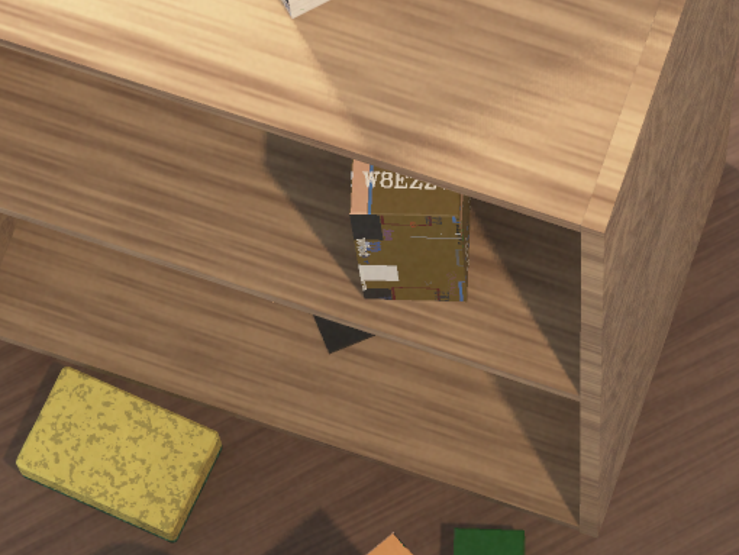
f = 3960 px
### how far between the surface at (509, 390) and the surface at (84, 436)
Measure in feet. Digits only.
0.9

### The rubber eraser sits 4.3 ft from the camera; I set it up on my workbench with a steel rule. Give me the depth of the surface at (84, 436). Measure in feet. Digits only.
8.3

